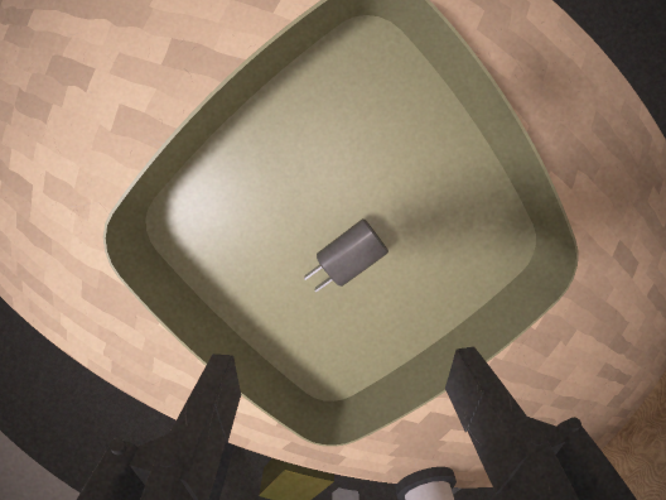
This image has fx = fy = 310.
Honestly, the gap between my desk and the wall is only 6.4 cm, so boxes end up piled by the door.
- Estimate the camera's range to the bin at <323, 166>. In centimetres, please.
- It's roughly 21.5 cm from the lens.
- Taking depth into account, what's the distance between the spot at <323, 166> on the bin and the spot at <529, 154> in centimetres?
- That's roughly 14.4 cm.
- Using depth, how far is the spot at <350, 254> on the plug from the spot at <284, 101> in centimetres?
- roughly 11.8 cm
